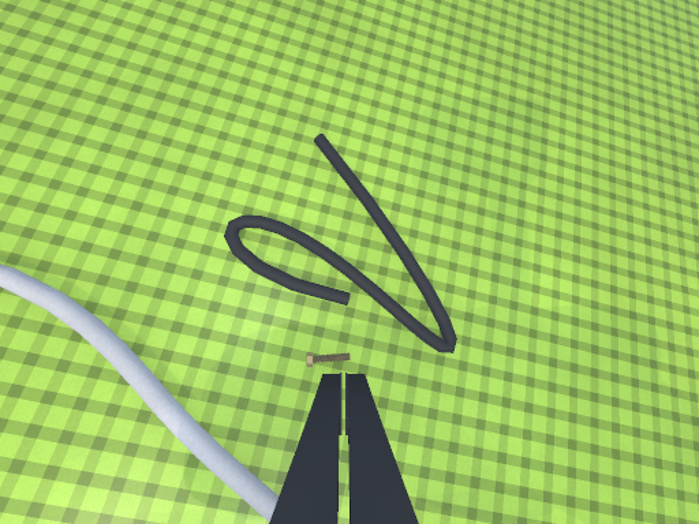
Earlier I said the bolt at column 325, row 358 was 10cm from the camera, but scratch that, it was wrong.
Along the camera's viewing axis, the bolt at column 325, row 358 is 11cm out.
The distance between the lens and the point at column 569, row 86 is 17cm.
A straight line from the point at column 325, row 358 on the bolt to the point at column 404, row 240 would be 6cm long.
